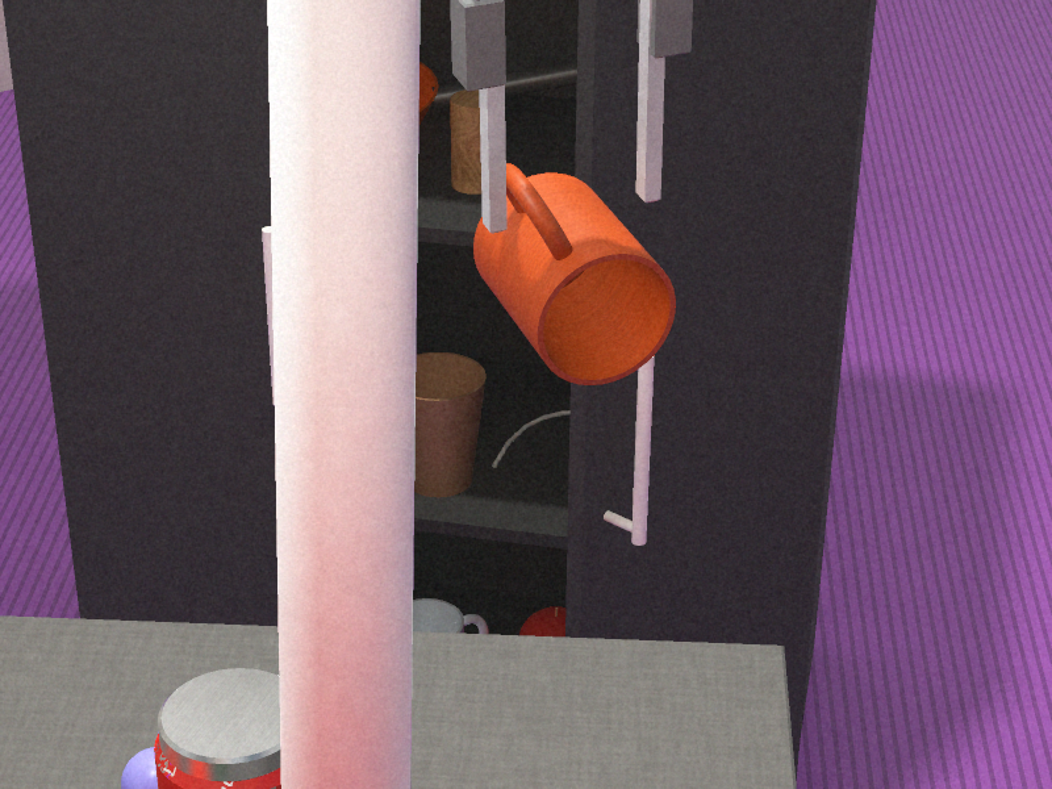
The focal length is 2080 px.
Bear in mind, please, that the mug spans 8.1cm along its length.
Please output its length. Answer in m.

0.081

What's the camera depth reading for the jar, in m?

0.823

